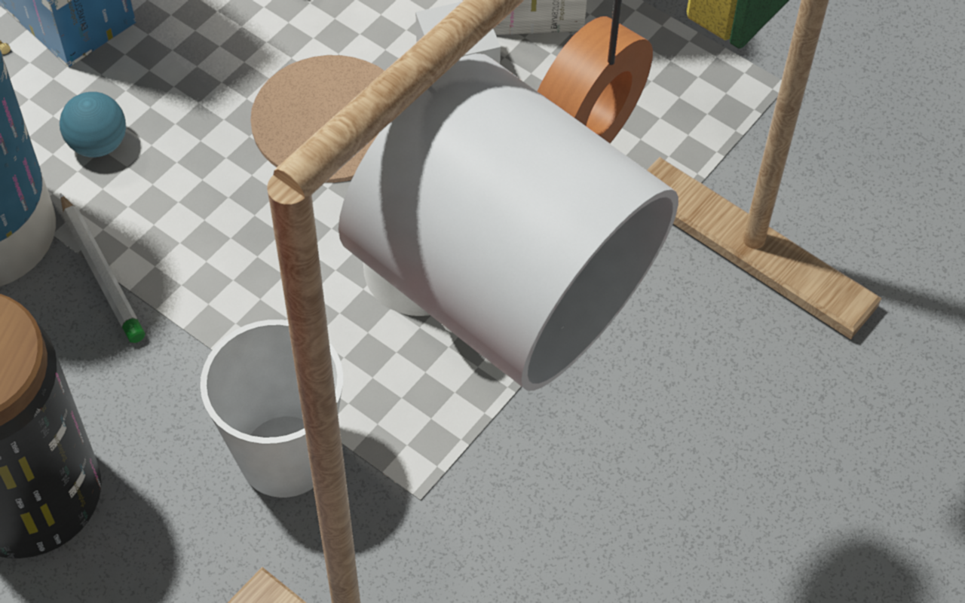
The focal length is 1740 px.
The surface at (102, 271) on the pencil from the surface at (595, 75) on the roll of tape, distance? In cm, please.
43.4 centimetres
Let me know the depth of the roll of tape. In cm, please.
67.7 centimetres
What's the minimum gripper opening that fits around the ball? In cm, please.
3.9 centimetres
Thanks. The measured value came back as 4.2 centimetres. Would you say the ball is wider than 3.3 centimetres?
Yes
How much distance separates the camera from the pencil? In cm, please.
109.6 centimetres
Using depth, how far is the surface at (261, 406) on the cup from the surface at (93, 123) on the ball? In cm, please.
23.2 centimetres
